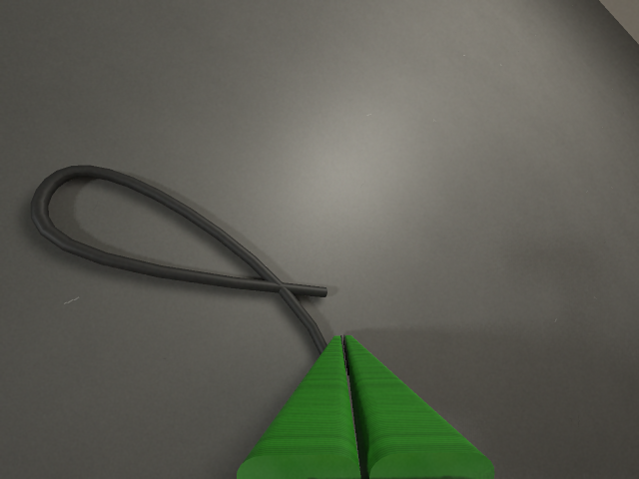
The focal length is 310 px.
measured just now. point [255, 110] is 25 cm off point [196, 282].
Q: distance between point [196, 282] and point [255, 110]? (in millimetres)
250
